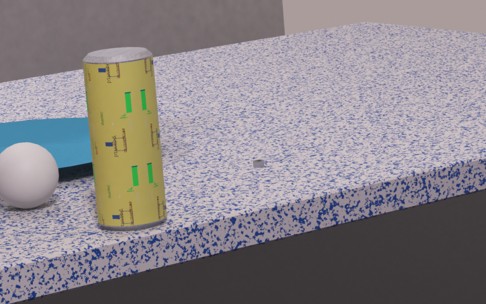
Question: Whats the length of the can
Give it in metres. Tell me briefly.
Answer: 0.14m.

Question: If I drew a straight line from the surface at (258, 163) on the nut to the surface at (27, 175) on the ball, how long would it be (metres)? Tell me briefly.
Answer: Roughly 0.22m in a straight line.

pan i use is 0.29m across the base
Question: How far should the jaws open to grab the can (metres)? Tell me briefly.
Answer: Looks like 0.05m.

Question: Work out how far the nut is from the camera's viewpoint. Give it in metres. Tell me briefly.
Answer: Roughly 1.5m.

